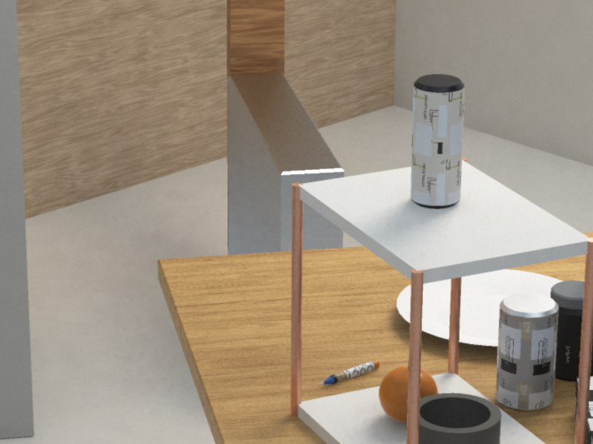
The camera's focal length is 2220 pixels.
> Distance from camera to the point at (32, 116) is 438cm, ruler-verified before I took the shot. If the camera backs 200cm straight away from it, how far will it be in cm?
638
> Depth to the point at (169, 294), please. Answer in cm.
240
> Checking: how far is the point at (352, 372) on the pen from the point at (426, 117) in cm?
35
